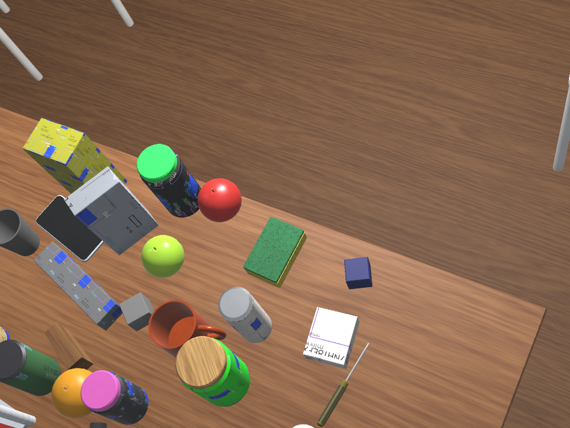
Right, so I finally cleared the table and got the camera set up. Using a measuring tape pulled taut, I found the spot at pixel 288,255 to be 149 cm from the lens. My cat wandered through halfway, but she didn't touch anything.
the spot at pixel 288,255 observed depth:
149 cm
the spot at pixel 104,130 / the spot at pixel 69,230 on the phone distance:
150.5 cm
